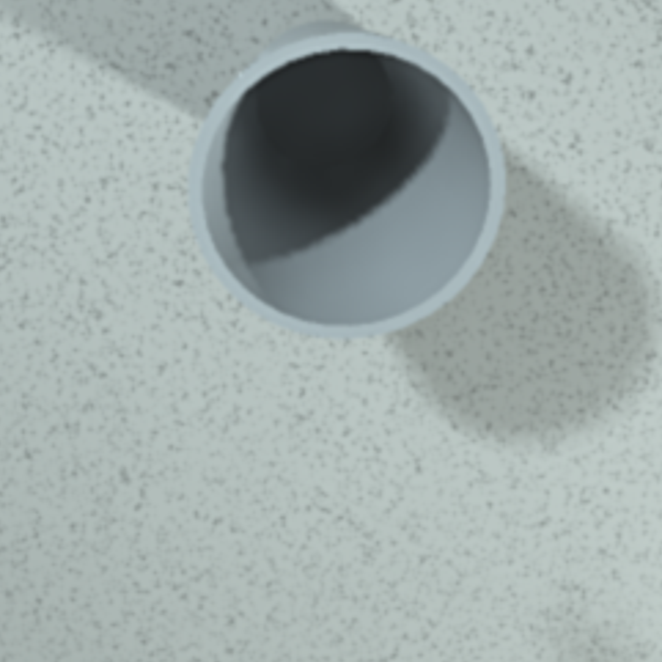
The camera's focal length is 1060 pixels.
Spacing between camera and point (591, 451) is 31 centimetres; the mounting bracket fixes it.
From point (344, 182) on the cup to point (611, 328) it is 9 centimetres.
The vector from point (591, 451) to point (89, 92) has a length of 17 centimetres.
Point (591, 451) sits 31 centimetres from the camera.
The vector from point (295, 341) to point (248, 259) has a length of 9 centimetres.
